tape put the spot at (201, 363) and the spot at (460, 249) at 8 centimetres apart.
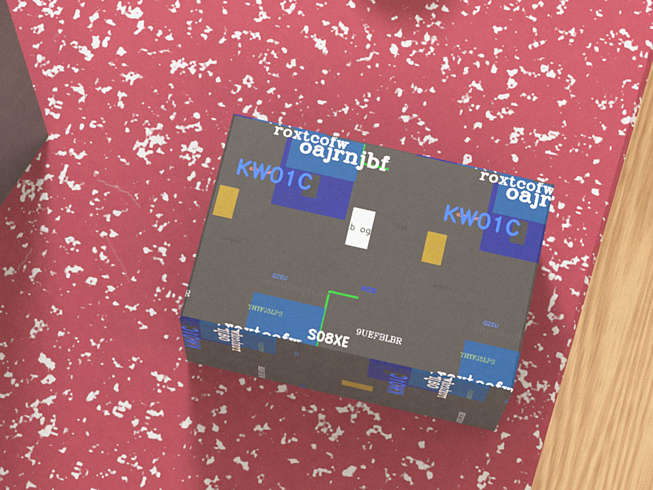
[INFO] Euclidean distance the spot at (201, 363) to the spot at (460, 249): 8 centimetres.
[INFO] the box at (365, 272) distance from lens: 48 centimetres.
